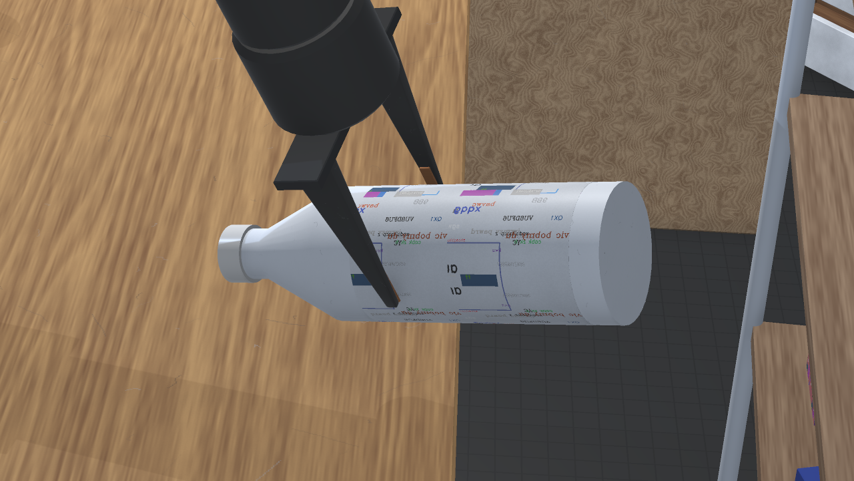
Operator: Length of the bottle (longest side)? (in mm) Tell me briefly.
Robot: 224 mm.
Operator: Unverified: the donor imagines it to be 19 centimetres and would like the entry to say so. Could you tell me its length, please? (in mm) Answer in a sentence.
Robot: I make the bottle about 224 mm.
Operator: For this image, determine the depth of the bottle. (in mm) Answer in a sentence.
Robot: That's 974 mm.
